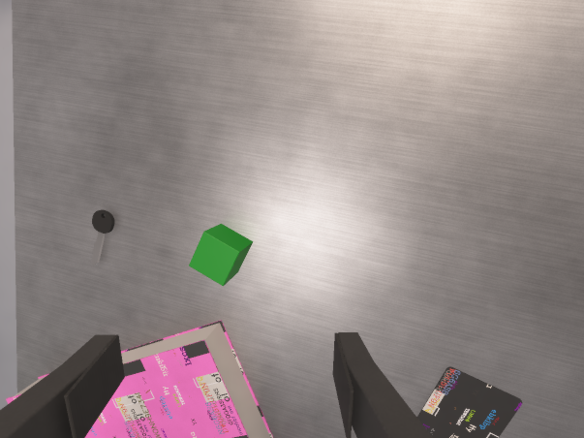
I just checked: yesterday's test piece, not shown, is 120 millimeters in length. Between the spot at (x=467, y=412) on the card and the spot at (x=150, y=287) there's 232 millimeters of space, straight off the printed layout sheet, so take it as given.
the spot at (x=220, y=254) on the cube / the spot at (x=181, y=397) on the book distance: 108 millimeters.
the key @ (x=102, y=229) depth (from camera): 227 millimeters.
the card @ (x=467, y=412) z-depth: 197 millimeters.
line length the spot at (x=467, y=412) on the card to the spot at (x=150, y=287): 232 millimeters.
